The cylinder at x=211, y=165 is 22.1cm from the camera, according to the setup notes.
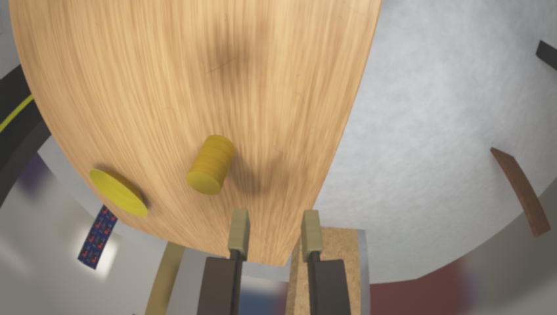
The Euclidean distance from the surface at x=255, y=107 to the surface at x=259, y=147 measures 6.2cm.
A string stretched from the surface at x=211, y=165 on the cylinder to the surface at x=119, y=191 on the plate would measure 44.4cm.
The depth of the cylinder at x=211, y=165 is 22.1cm.
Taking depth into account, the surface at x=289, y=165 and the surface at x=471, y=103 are 155.4cm apart.
